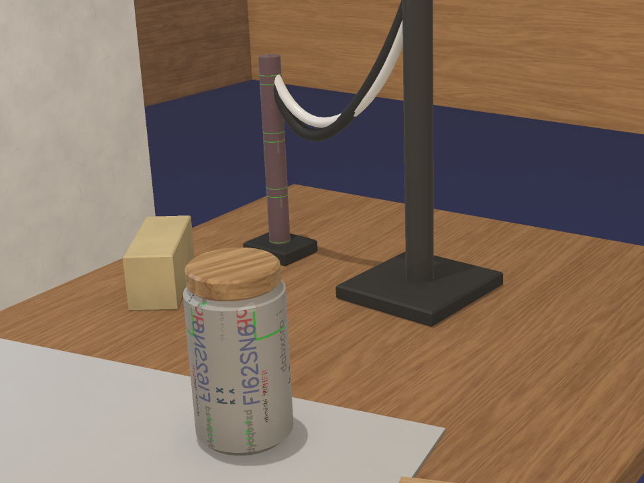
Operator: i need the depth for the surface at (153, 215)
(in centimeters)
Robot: 154
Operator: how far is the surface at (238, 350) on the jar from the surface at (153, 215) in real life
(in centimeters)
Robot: 87
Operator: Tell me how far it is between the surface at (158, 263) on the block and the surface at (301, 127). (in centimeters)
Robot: 20
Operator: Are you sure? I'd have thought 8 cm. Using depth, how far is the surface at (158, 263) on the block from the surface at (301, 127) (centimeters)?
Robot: 20
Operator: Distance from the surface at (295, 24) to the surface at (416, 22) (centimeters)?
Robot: 424
